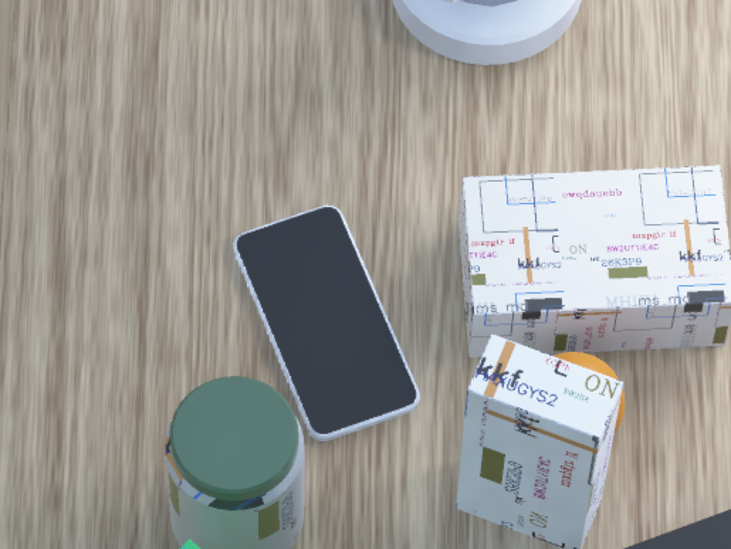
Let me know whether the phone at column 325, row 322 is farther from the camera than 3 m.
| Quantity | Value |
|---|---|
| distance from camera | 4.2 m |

yes

